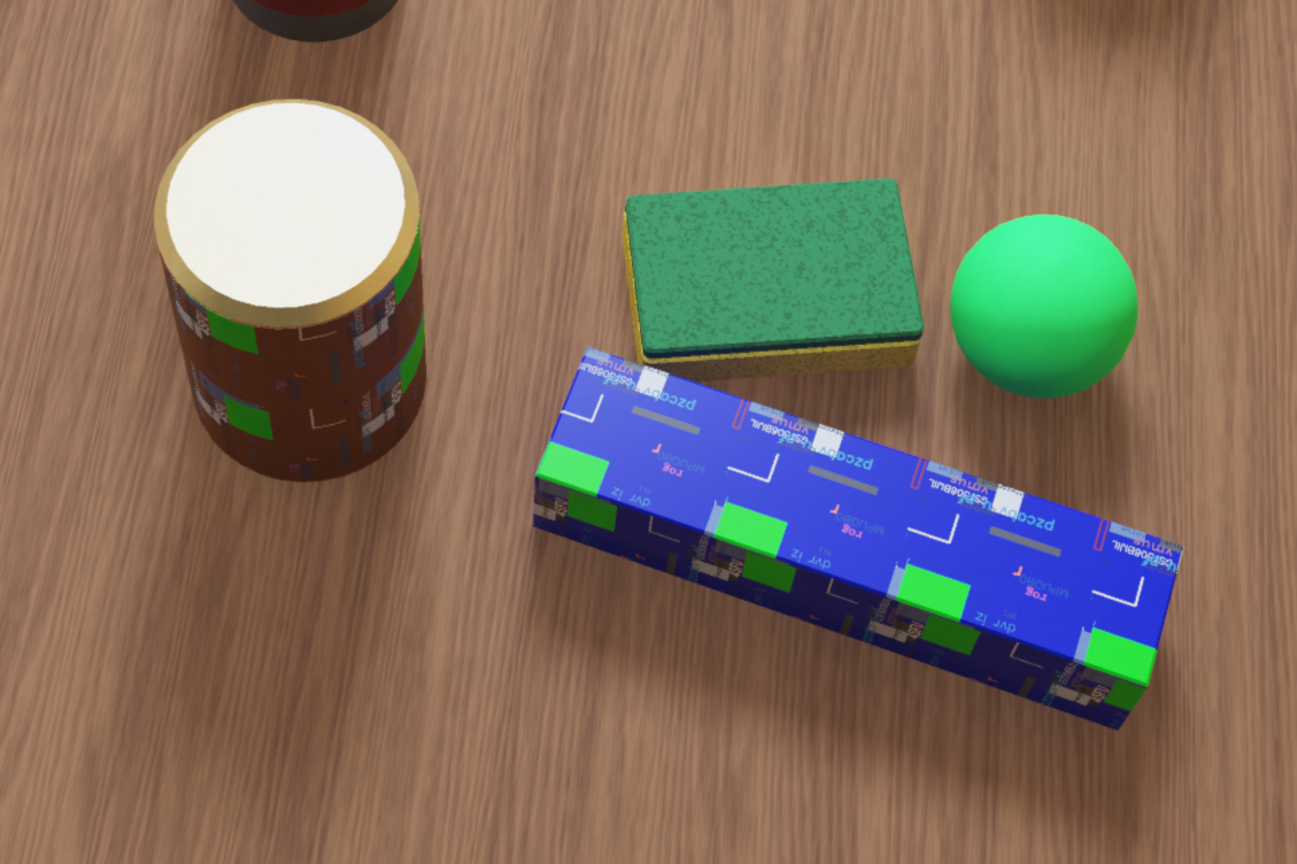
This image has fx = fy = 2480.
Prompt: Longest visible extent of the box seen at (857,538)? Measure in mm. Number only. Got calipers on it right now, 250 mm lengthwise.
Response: 250

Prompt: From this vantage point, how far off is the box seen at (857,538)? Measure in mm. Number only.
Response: 984

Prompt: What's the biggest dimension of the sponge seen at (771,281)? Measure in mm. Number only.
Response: 123

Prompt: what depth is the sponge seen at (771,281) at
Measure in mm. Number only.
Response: 1063

